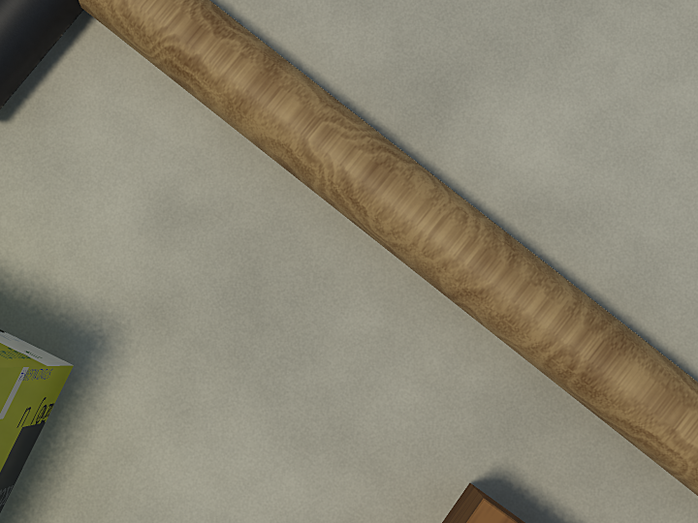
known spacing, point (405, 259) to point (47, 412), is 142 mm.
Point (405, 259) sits 412 mm from the camera.
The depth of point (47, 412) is 425 mm.
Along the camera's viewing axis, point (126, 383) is 431 mm out.
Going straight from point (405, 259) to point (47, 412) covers 142 mm.
